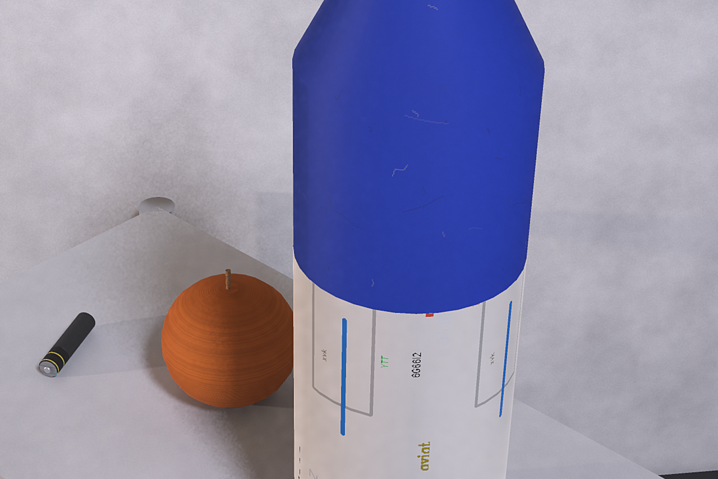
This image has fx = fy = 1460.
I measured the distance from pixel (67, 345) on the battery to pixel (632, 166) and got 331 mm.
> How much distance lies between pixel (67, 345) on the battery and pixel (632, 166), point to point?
I'll go with the given 331 mm.
